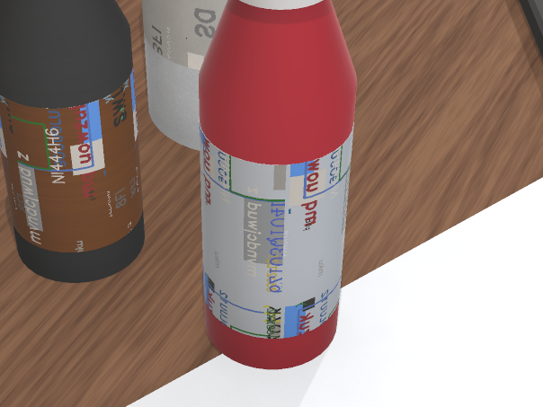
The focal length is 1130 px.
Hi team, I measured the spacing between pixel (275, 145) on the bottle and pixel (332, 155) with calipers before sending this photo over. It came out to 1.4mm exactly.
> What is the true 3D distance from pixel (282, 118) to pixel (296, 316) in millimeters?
78mm
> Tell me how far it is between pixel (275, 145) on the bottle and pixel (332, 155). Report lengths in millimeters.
Roughly 19mm. The 1.4mm figure must have the wrong number or unit.
